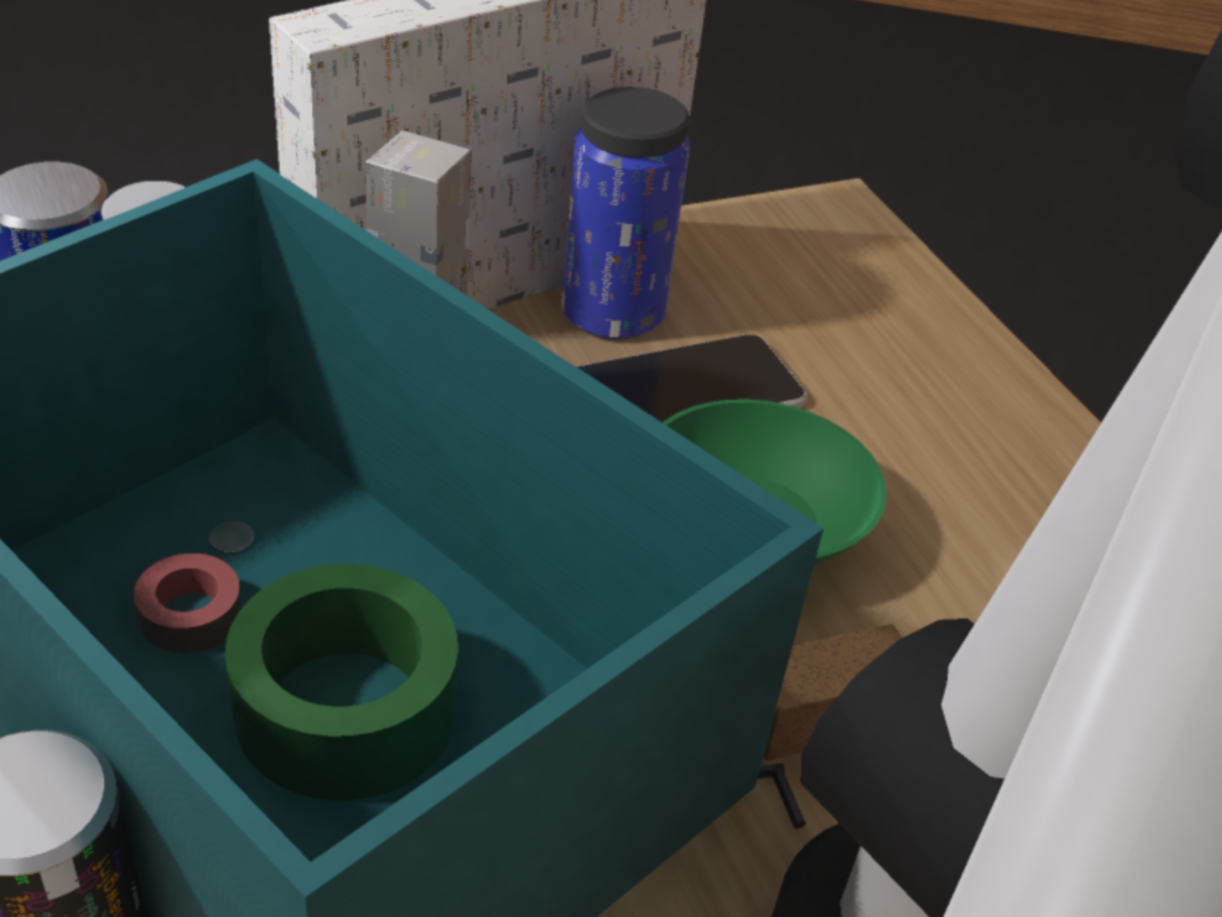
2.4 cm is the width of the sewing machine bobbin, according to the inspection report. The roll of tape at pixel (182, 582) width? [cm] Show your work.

Distance from the camera ~ 75.7 cm
Edges: (137, 613), (239, 593)
Size in pixels = sqrt((239 - 137)**2 + (613 - 593)**2) = 104 px
Focal length ~ 1480 px
Real size = distance from the camera * size in pixels / focal length = 75.7 * 104 / 1480 = 5.3 cm
